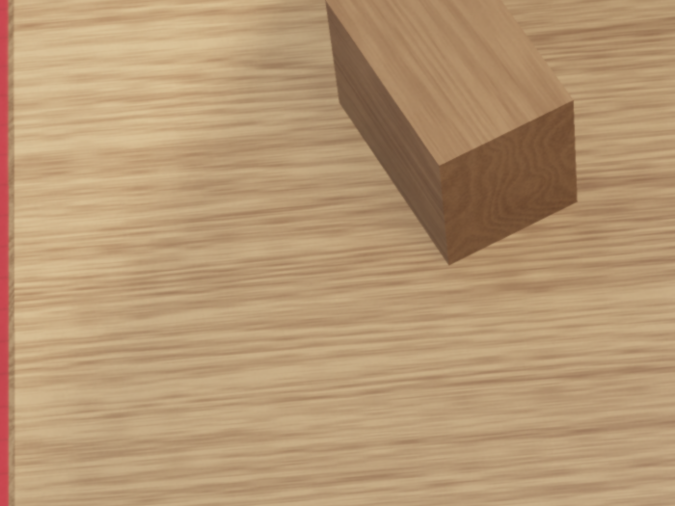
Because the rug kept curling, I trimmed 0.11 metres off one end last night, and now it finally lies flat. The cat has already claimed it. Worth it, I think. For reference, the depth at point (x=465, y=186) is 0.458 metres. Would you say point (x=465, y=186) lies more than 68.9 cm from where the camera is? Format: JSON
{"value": false}
